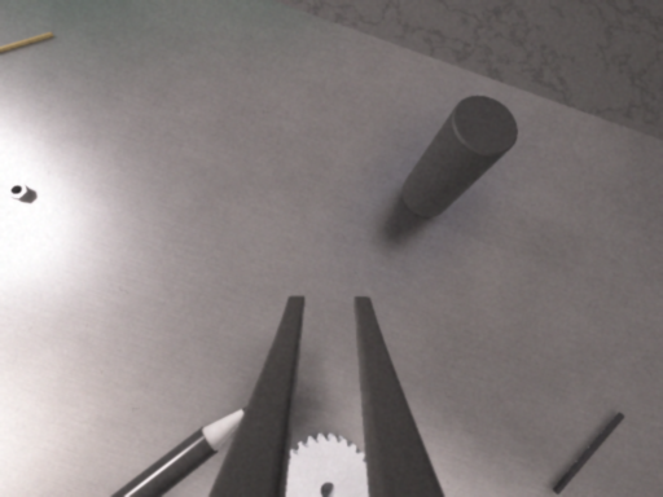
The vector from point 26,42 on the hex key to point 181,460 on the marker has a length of 29 cm.
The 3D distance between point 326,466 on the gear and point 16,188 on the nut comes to 24.6 cm.
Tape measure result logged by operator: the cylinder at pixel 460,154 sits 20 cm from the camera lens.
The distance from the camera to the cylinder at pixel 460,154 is 20 cm.
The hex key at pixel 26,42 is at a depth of 26.8 cm.
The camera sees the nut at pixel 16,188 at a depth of 23.9 cm.
